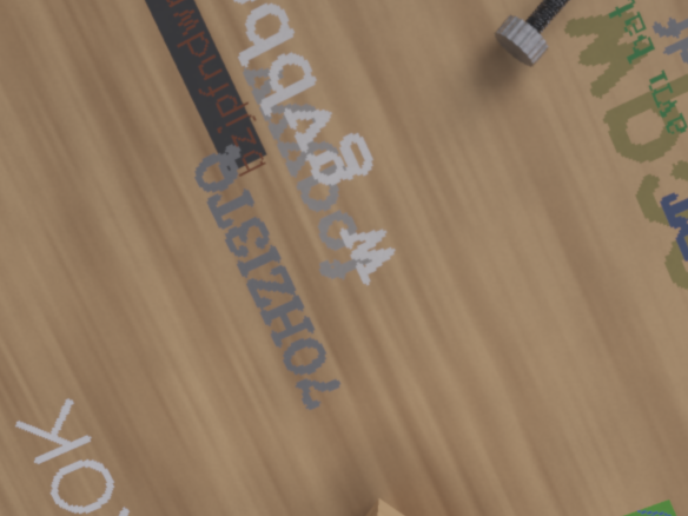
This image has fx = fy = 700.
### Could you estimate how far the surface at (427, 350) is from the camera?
0.146m

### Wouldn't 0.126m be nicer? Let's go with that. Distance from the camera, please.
0.146m

